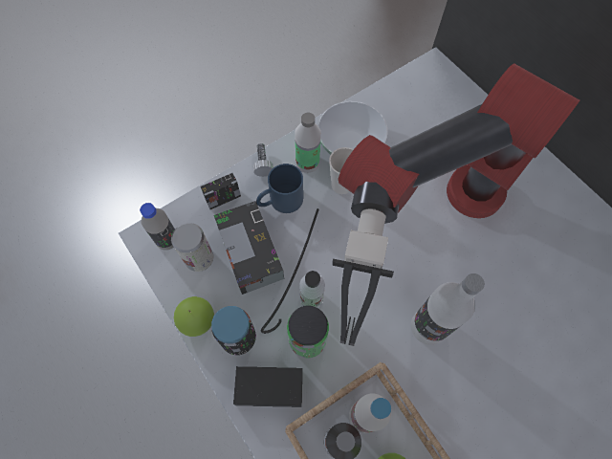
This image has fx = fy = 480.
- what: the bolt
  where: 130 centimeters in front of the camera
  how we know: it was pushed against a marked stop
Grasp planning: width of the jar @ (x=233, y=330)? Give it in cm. 8.2
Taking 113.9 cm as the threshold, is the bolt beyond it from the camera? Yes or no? Yes
